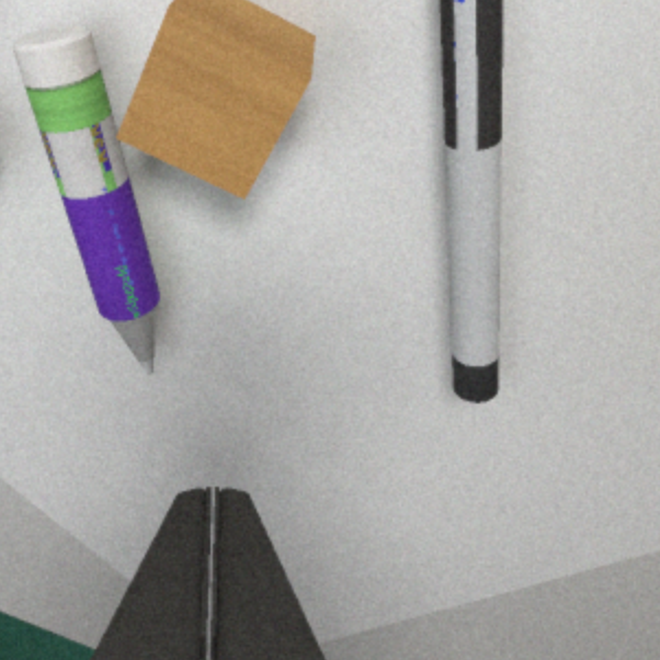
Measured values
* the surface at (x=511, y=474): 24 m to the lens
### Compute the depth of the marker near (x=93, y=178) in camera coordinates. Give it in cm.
15.5 cm

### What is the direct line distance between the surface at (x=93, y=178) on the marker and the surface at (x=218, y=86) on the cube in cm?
4.5 cm

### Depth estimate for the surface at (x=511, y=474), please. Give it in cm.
About 24.3 cm, going by the photo. Is 24 m a typo?

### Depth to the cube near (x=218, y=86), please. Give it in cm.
12.8 cm

